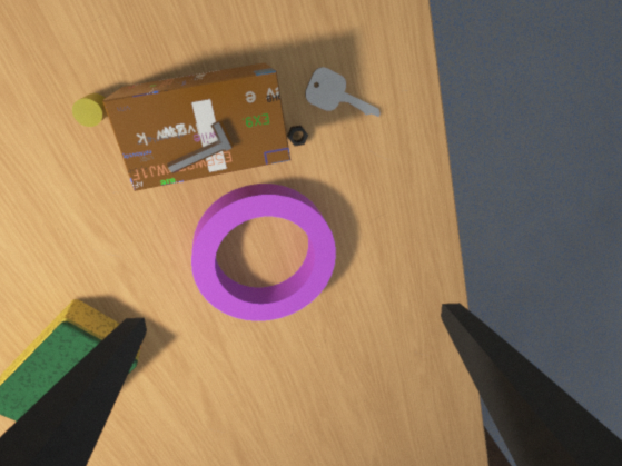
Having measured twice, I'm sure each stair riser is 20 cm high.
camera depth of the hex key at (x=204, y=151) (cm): 23
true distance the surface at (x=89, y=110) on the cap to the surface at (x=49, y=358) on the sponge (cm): 18.3
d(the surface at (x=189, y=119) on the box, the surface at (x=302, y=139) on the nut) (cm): 9.5
